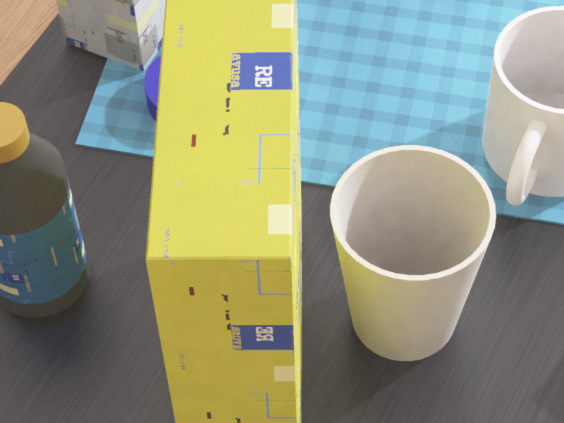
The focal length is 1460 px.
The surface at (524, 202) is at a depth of 884 millimeters.
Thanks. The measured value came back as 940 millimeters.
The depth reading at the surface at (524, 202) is 940 millimeters.
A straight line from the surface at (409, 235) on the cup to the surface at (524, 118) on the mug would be 101 millimeters long.
